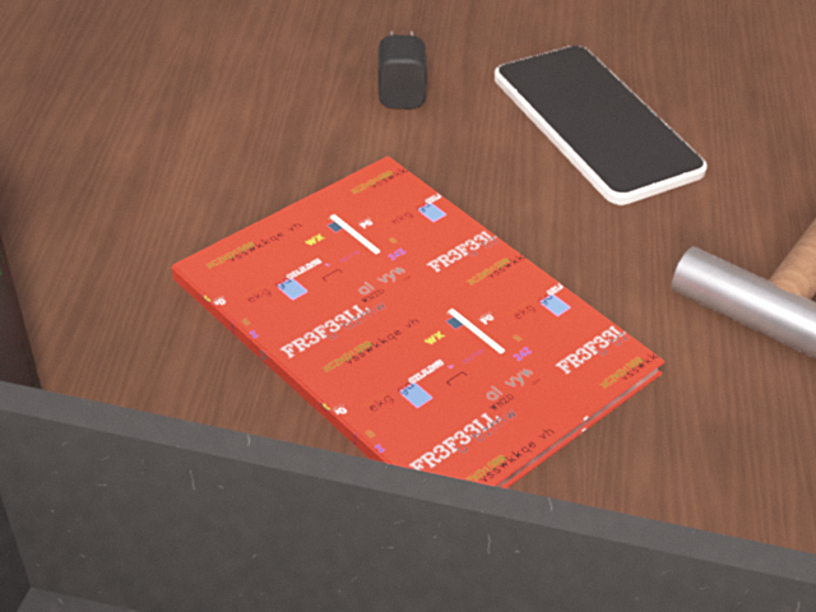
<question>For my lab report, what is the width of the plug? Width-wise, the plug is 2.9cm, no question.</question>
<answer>2.9cm</answer>
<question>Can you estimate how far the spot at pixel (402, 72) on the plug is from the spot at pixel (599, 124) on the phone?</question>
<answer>12.7cm</answer>
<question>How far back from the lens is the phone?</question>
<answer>81.8cm</answer>
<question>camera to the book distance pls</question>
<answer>67.3cm</answer>
